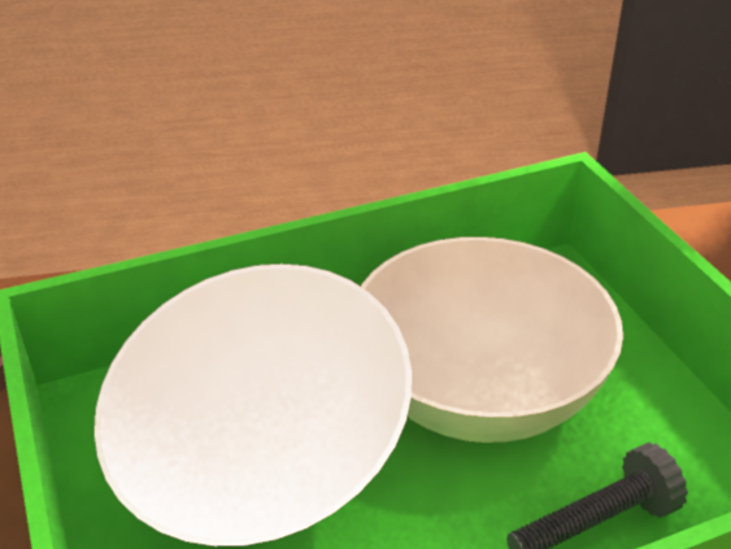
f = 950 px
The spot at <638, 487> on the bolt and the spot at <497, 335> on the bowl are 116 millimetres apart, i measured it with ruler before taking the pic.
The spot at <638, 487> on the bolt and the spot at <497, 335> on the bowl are 116 millimetres apart.
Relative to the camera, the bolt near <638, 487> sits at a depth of 381 millimetres.
